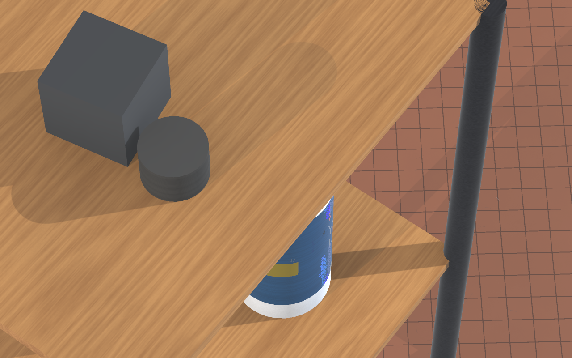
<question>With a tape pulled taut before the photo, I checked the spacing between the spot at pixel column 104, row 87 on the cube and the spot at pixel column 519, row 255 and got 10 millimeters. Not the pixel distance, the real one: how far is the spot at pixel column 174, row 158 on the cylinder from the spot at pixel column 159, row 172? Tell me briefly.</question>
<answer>Looks like 9 millimeters.</answer>
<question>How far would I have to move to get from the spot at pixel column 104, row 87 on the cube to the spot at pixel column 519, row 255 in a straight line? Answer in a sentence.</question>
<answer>It looks closer to 840 millimeters, so I'd double-check that 10 millimeters.</answer>
